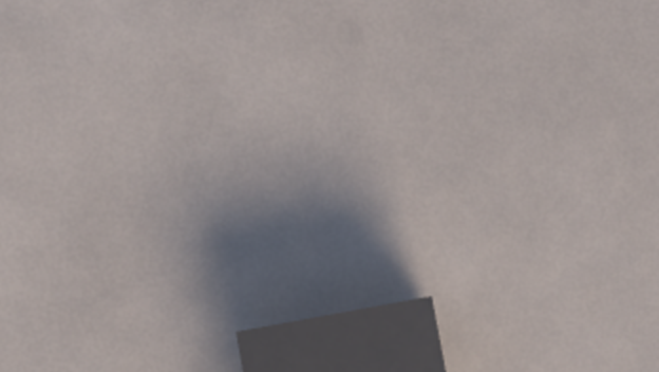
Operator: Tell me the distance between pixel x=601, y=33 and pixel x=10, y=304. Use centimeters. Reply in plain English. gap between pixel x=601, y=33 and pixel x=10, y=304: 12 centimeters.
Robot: No need to estimate: it's 12 cm.
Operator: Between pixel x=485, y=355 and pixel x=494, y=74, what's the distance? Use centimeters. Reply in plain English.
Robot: I get 5.4 cm.
